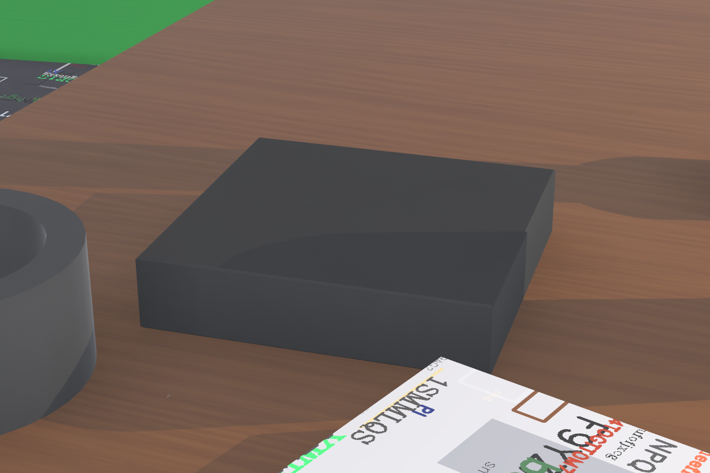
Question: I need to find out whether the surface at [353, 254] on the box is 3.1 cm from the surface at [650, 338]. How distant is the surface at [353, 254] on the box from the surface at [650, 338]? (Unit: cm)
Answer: roughly 11.4 cm

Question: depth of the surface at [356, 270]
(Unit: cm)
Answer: roughly 50.6 cm

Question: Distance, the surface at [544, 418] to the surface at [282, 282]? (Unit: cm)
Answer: roughly 12 cm

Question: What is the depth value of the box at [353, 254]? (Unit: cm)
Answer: roughly 51.8 cm

